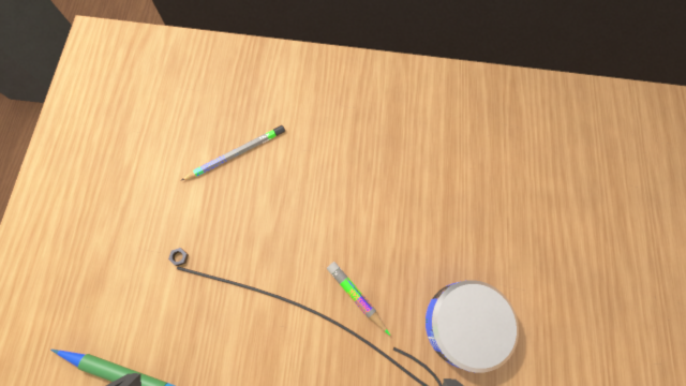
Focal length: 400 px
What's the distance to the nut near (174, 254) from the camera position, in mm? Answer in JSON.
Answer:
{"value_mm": 417}
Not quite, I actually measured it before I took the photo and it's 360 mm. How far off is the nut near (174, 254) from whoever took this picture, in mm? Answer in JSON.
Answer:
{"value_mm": 360}
